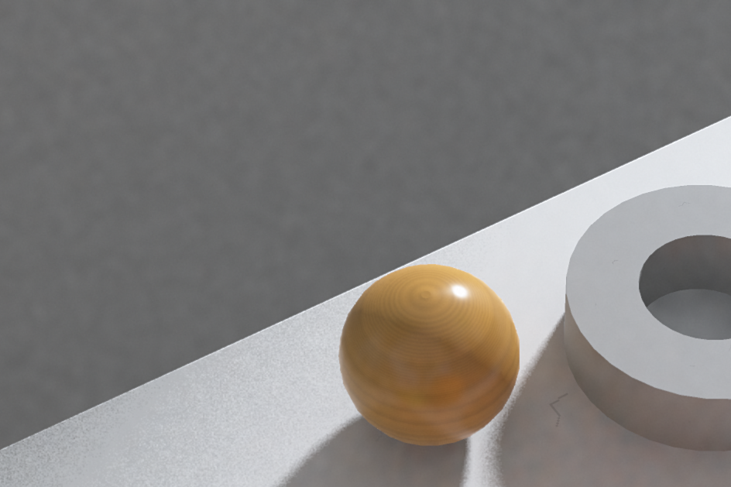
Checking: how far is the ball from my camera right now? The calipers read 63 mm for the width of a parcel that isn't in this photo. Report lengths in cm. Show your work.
Actual size ≈ 3.9 cm
Endpoints: (338, 354), (519, 354)
Size in the image = 519 - 338 = 181 px
Focal length ≈ 1640 px
Distance from the camera = focal length × actual size / size in the image = 1640 × 3.9 / 181 = 35.3 cm
